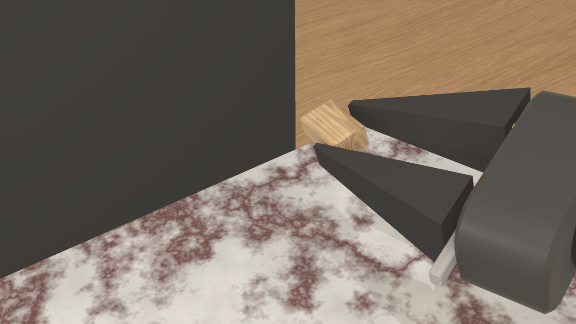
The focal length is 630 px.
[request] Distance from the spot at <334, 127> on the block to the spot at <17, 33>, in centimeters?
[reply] 49.7 cm
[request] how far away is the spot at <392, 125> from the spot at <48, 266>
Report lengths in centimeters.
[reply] 38.3 cm
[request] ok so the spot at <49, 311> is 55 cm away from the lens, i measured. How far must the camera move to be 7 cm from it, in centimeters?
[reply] 48 cm
